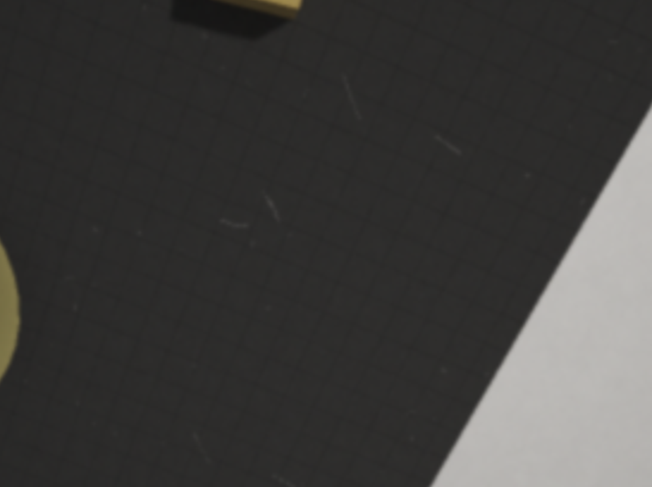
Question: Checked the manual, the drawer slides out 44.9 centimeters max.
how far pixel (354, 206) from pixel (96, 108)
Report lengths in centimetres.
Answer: It comes to 15.4 cm.

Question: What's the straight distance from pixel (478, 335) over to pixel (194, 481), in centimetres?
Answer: About 20.2 cm, straight-line.

